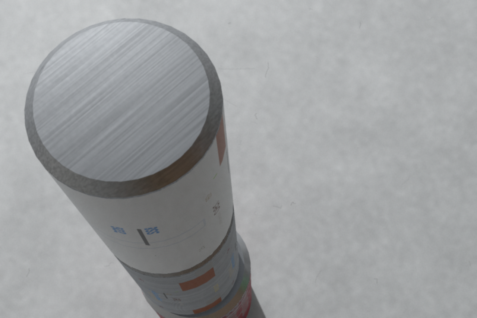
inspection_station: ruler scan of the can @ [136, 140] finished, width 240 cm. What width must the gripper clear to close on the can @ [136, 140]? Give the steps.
240 cm can't be right, so I'll go by the picture.
Depth ≈ 23.9 cm
Edge pixels: (70, 200), (220, 81)
Span in the image = √((220 - 70)² + (200 - 81)²) = 191 px
Focal length ≈ 710 px
True span = depth × span in the image / focal length = 23.9 × 191 / 710 = 6.4 cm
